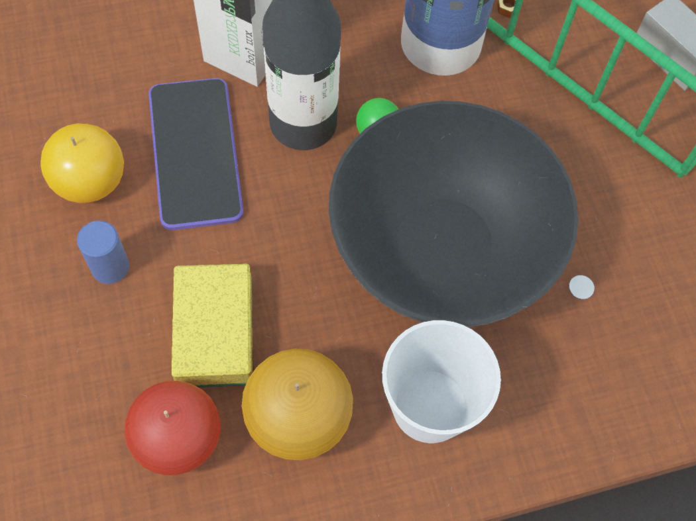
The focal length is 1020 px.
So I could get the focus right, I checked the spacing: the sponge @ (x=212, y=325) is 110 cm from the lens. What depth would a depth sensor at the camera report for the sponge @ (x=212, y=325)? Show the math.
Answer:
Distance from the camera = 110.0 cm (your figure)
So the depth is 110.0 cm.
